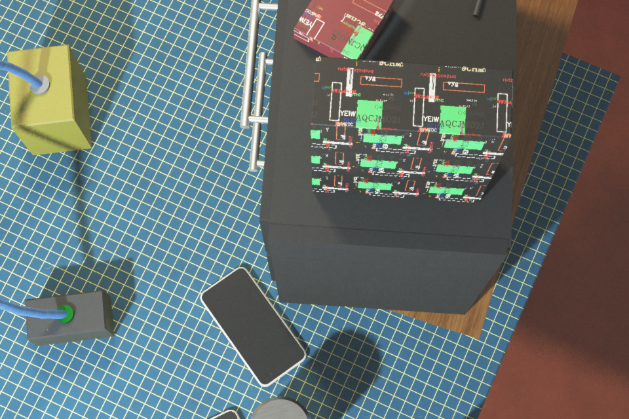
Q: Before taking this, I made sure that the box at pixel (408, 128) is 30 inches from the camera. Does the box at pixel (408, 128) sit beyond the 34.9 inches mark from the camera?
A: No.
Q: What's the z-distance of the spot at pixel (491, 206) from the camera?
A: 36.1 inches.
